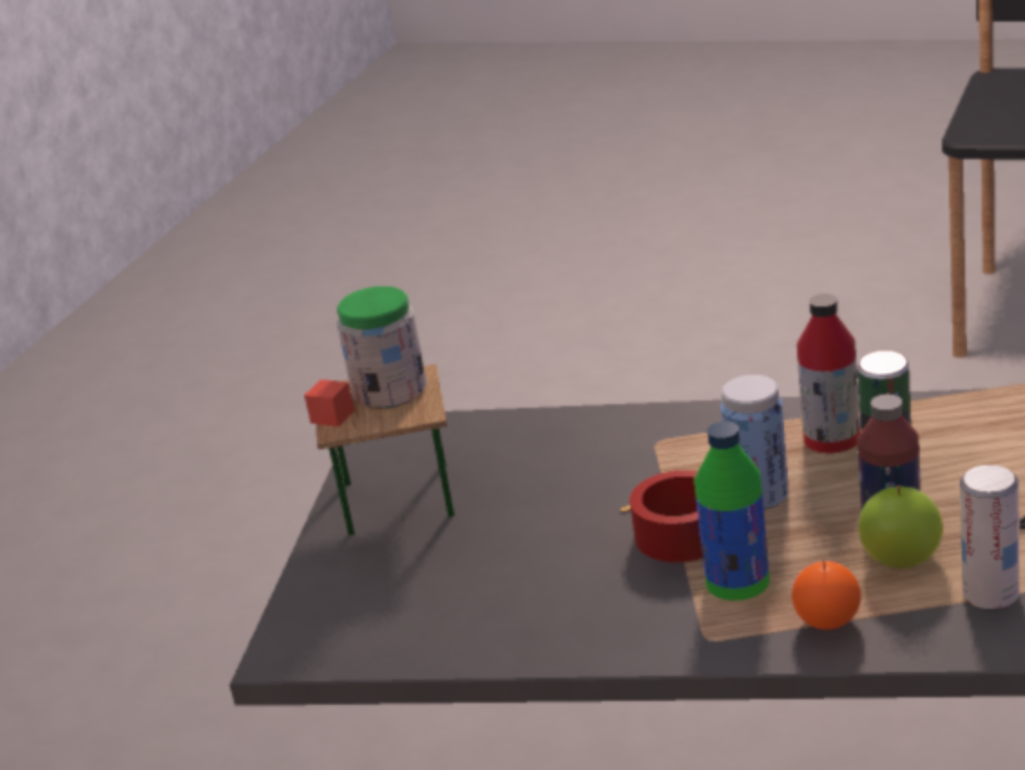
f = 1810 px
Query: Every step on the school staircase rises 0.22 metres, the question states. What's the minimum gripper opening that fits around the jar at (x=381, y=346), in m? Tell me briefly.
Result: Around 0.08 metres across.
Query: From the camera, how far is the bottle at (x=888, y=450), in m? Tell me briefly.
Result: Roughly 1.79 metres.
